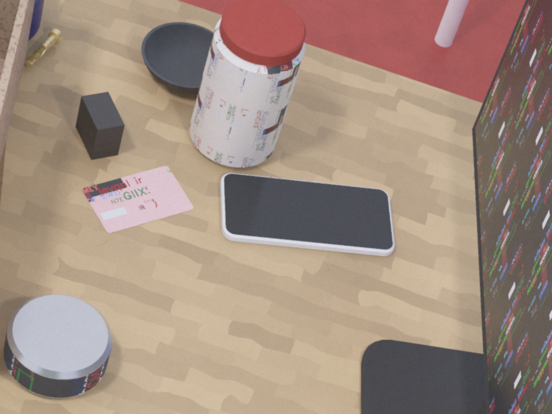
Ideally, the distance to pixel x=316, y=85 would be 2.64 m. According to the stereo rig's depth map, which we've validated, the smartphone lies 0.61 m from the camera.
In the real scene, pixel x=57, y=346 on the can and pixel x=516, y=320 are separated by 0.36 m, point to point.
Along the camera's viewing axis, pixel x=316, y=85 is 1.89 m out.
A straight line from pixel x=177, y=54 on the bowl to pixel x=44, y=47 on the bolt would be 0.13 m long.
